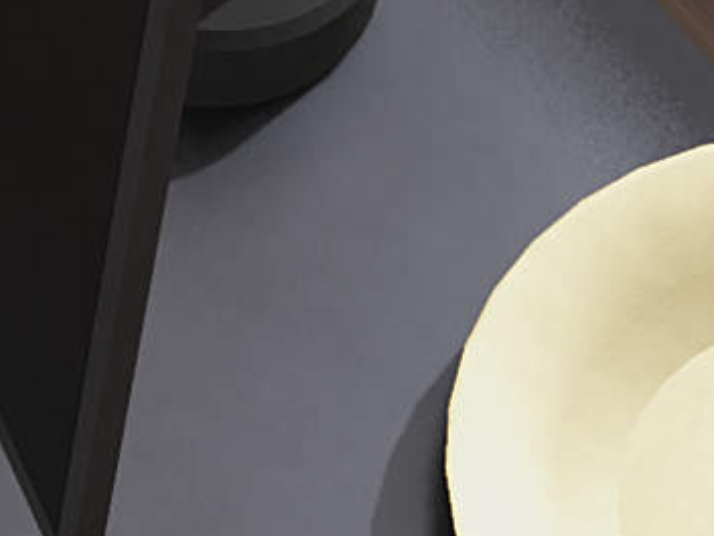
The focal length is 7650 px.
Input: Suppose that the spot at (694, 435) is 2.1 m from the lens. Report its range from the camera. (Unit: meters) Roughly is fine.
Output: 2.1
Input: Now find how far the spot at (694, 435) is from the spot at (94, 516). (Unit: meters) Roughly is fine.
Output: 0.3
